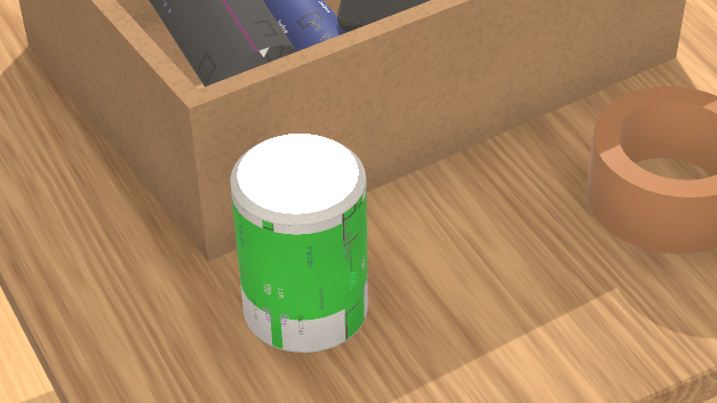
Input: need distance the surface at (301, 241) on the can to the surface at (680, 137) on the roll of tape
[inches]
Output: 12.1 inches
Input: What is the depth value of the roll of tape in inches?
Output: 39.6 inches
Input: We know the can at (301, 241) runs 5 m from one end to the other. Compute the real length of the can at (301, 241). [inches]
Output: I think there's been a mix-up: it looks like 5 inches, not 5 m.
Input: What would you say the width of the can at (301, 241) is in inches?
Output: 2.8 inches
